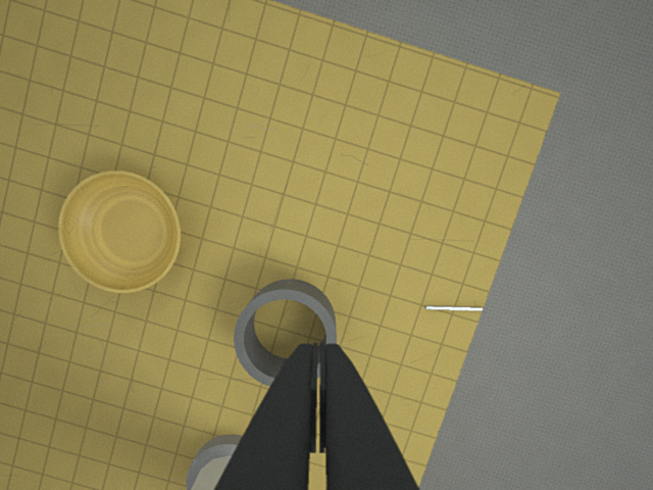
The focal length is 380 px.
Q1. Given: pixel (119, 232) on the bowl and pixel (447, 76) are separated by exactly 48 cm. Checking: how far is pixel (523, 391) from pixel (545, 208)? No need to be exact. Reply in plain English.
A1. The vector from pixel (523, 391) to pixel (545, 208) has a length of 70 cm.

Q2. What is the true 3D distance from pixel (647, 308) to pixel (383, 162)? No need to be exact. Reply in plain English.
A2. A straight line from pixel (647, 308) to pixel (383, 162) would be 149 cm long.

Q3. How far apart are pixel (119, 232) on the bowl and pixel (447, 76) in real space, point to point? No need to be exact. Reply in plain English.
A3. The straight-line distance between pixel (119, 232) on the bowl and pixel (447, 76) is 48 cm.

